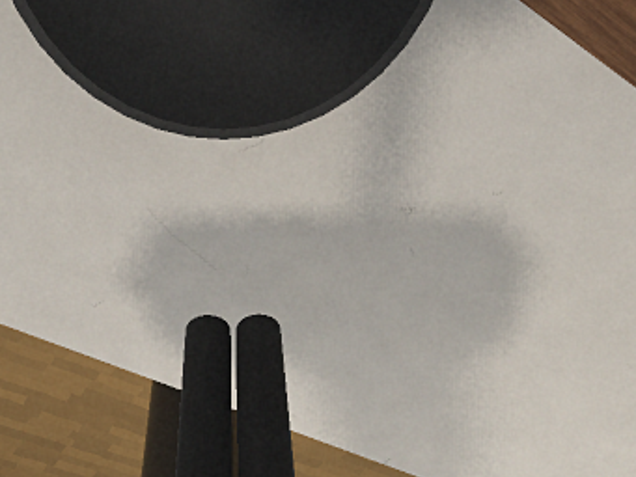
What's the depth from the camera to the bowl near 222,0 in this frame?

Approx. 17cm

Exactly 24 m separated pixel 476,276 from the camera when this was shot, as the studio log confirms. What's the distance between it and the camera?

It looks closer to 24.5cm, so I'd double-check that 24 m.

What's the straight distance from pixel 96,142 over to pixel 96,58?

Approx. 4.1cm

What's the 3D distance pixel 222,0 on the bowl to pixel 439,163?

Approx. 8.6cm

